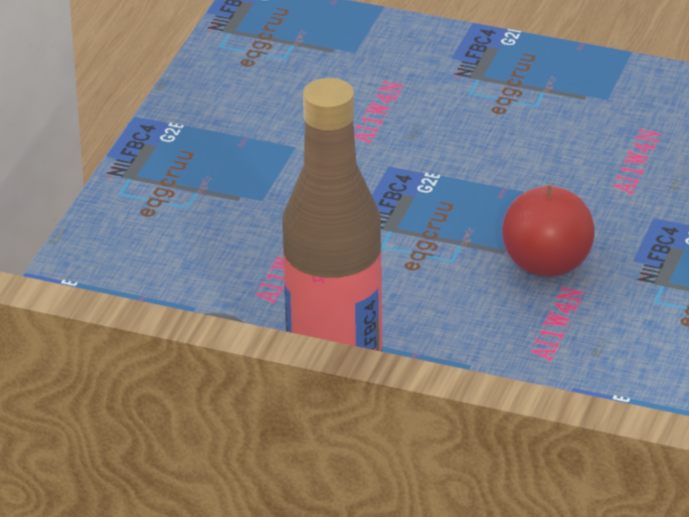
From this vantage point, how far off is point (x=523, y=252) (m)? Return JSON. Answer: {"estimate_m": 2.29}
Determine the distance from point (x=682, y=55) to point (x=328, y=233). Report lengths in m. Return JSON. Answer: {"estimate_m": 2.09}
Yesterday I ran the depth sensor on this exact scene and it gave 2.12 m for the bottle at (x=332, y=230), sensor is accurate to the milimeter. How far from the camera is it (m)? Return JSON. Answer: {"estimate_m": 2.12}
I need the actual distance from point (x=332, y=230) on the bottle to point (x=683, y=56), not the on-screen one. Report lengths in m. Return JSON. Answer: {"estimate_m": 2.09}
